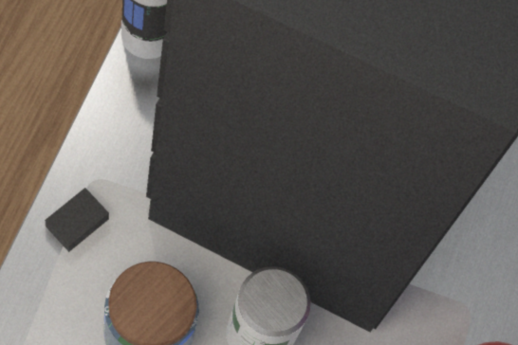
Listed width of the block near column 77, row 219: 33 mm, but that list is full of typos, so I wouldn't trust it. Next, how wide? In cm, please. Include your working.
Depth ≈ 131.8 cm
Edge pixels: (55, 237), (98, 202)
Span in pixels = √((98 − 55)² + (237 − 202)²) = 55 px
Focal length ≈ 1310 px
Actual span = depth × span in pixels ÷ focal length = 131.8 × 55 ÷ 1310 = 5.5 cm
